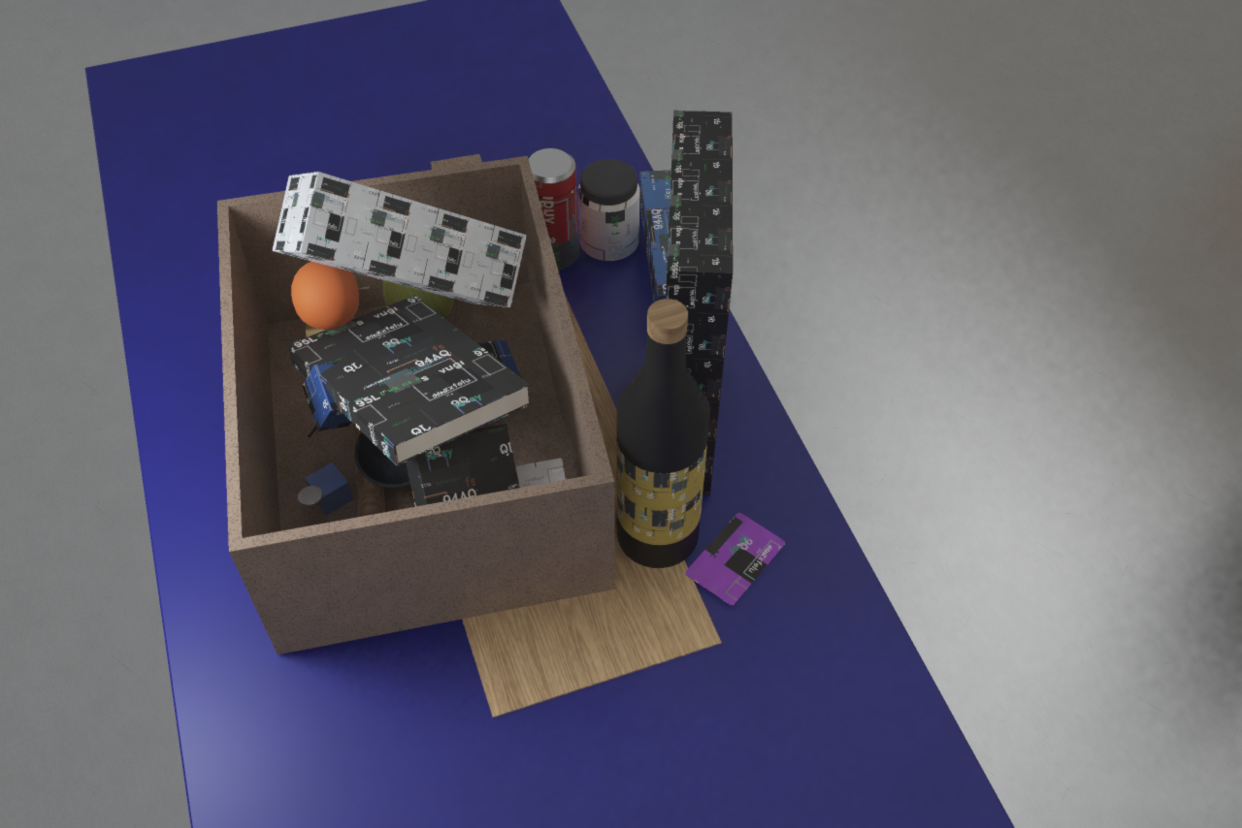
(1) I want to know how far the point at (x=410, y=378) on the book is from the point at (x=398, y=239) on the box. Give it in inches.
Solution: about 4.7 in
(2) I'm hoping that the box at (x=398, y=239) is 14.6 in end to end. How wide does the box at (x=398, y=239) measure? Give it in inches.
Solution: about 2.8 in
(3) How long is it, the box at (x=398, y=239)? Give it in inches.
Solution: about 8.4 in
